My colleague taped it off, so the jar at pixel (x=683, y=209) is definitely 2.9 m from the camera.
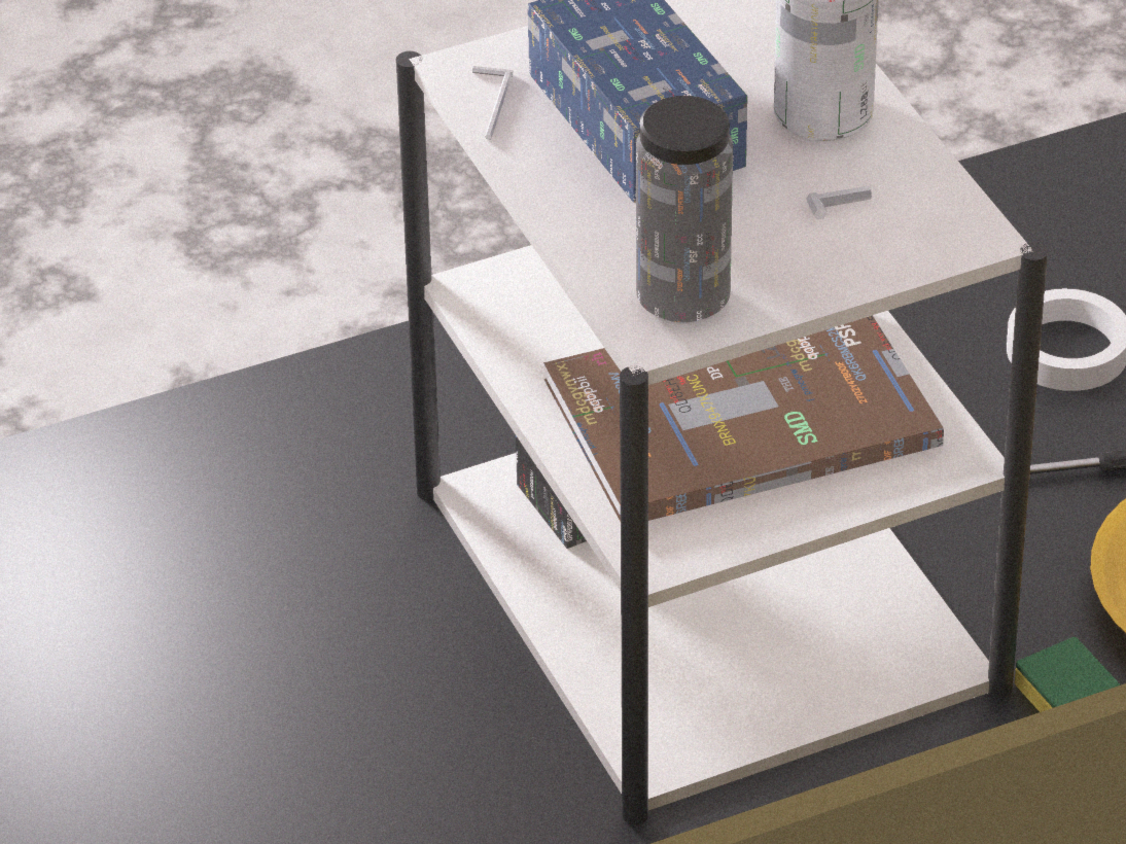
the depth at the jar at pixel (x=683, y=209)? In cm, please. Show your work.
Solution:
Distance from the camera = 290.0 cm (as stated)
So the depth is 290.0 cm.
